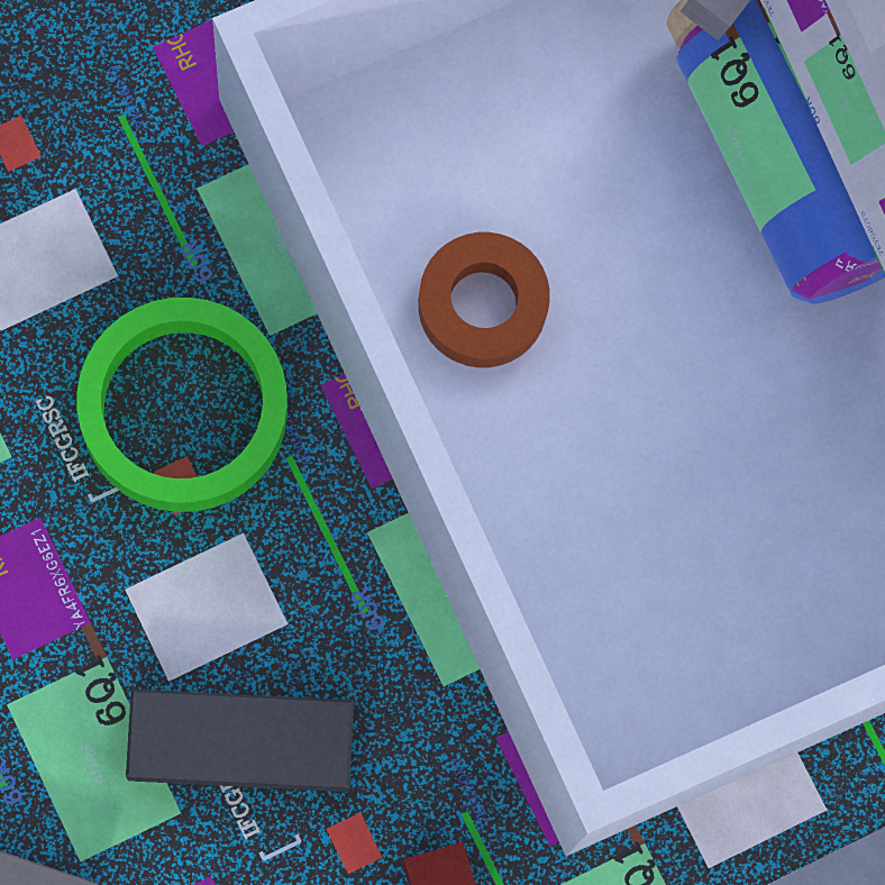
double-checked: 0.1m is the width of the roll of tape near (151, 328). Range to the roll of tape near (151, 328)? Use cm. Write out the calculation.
Real span ≈ 10.0 cm, as given
Opposite edges: (78, 404), (286, 404)
Apparent span = 286 - 78 = 208 px
Focal length ≈ 3290 px
Distance from the camera = focal length · real span / apparent span = 3290 · 10.0 / 208 = 158.2 cm
